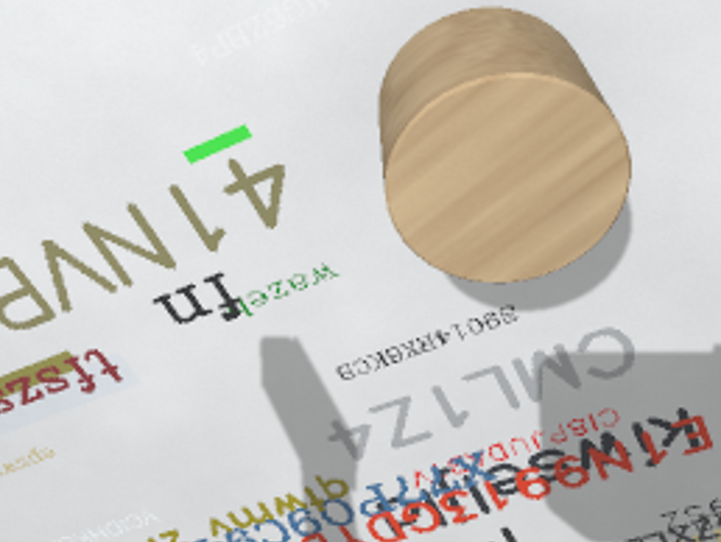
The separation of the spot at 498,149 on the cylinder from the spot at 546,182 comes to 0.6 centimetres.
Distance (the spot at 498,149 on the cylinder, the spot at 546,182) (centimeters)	0.6
